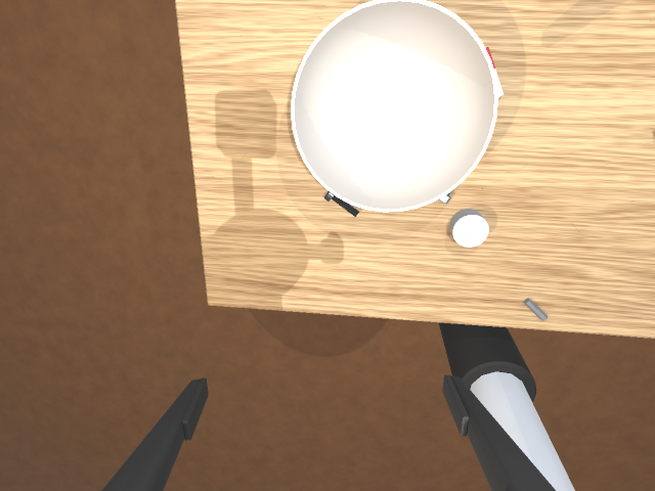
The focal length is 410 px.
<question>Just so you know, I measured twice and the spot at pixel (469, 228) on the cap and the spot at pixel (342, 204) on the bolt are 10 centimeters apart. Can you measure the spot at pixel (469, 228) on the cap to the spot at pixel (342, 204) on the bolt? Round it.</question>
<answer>10 centimeters</answer>
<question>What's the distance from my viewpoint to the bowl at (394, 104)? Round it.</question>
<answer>~30 centimeters</answer>
